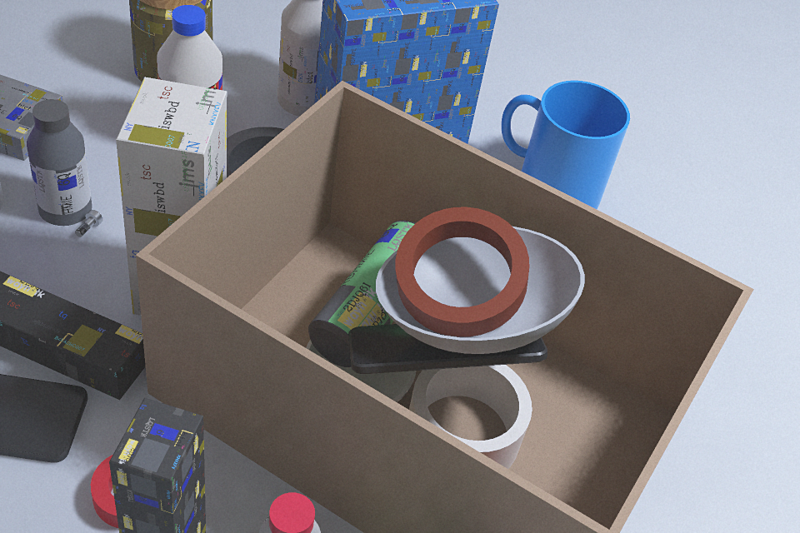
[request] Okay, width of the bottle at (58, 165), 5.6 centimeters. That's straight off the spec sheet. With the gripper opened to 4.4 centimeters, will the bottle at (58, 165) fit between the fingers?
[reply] no
